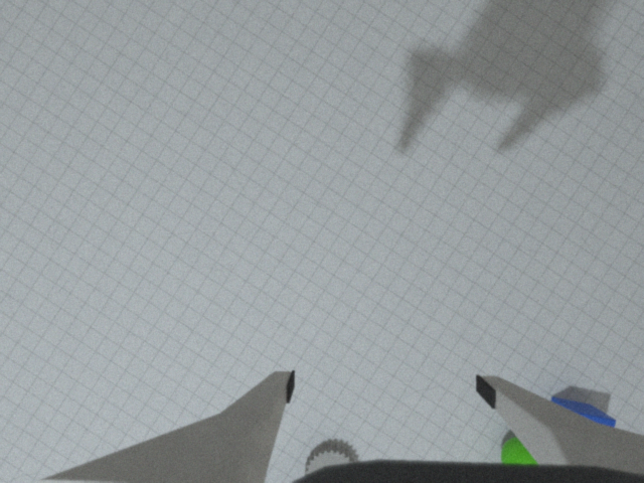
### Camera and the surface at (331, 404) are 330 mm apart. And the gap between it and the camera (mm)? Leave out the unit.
330

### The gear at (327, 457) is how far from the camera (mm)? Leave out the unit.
317

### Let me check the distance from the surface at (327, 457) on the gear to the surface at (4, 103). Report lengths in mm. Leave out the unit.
358

